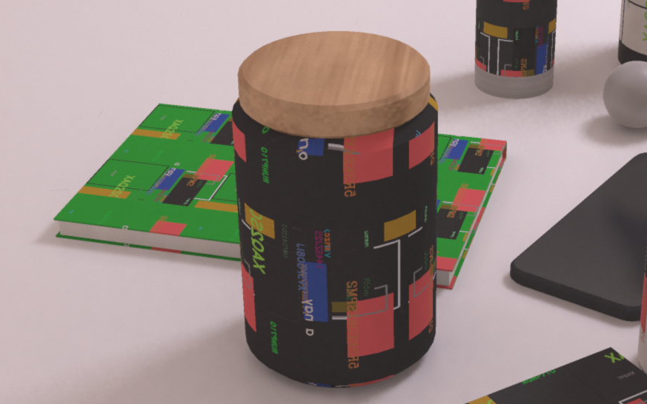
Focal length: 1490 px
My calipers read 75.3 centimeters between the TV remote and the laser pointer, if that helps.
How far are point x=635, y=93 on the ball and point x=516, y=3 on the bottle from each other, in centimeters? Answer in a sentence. A string stretched from point x=635, y=93 on the ball to point x=516, y=3 on the bottle would measure 9.2 centimeters.
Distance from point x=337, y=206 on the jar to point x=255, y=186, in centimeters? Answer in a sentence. The segment joining point x=337, y=206 on the jar and point x=255, y=186 has a length of 3.8 centimeters.
